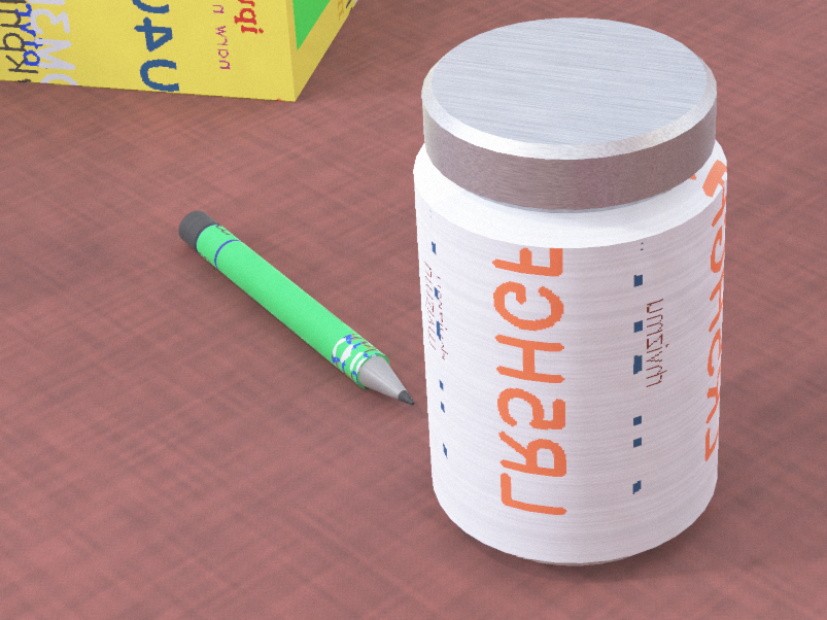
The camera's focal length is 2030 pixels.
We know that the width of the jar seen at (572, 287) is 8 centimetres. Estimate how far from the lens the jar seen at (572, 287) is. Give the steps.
Actual size = 8.0 cm (given)
Opposite edges: (421, 292), (722, 292)
Size in pixels = 722 - 421 = 301 px
Distance from the camera = focal length * actual size / size in pixels = 2030 * 8.0 / 301 = 54.0 cm
